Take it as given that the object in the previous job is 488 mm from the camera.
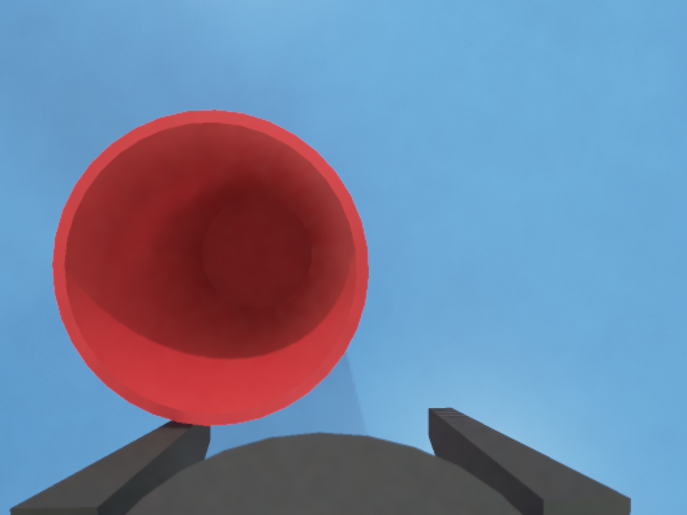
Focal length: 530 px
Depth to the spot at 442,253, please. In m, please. Looks like 0.238 m.
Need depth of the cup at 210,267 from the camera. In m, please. Somewhere near 0.228 m.
